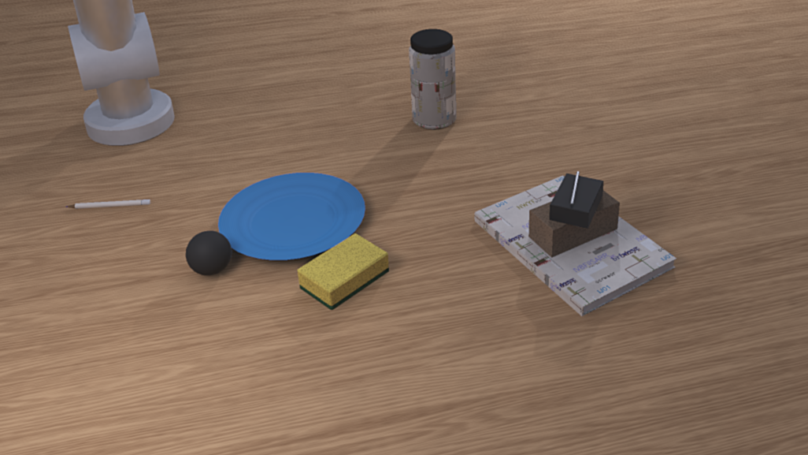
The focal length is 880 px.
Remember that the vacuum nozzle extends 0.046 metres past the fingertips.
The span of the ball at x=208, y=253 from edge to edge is 0.055 metres.
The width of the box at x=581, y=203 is 0.056 metres.
